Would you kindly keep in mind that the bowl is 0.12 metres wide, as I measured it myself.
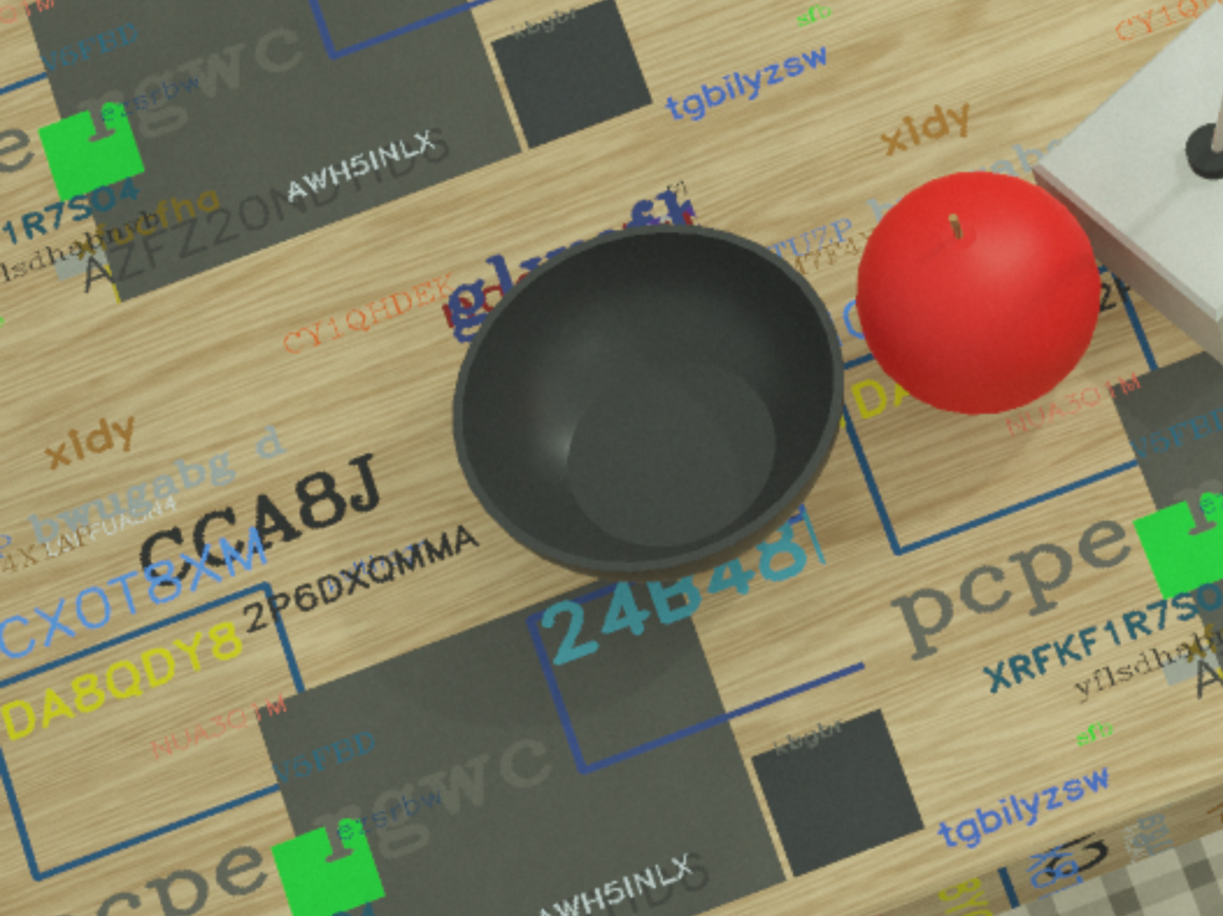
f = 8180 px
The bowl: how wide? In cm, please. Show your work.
True span = 12.0 cm, as given
No estimate is needed, so the answer is 12.0 cm.
